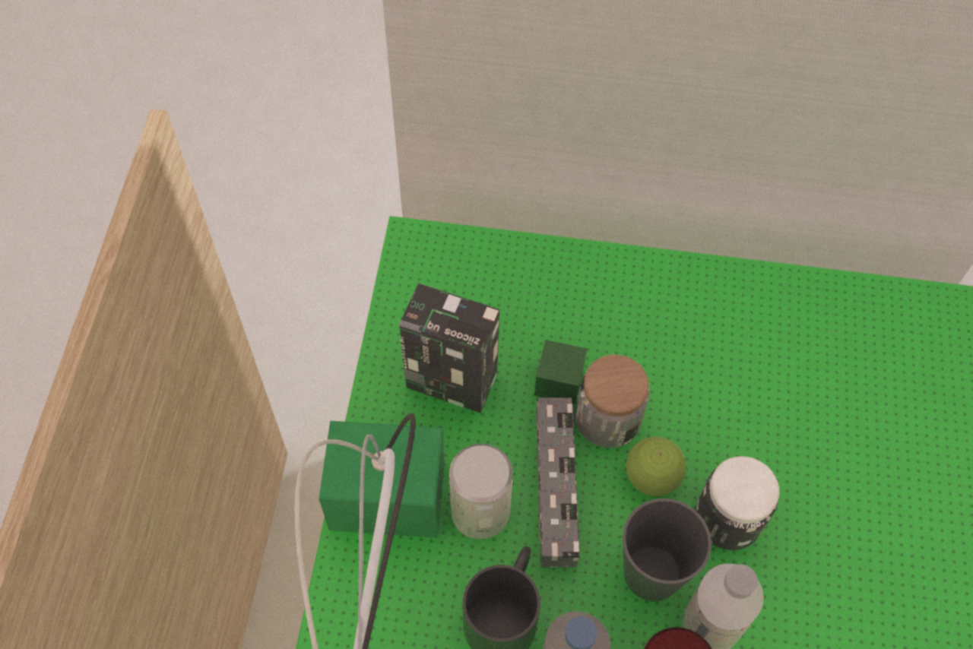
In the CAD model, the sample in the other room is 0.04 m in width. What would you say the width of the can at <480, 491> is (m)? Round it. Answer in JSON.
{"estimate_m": 0.06}
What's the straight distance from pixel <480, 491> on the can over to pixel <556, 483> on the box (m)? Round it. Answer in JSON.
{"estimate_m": 0.12}
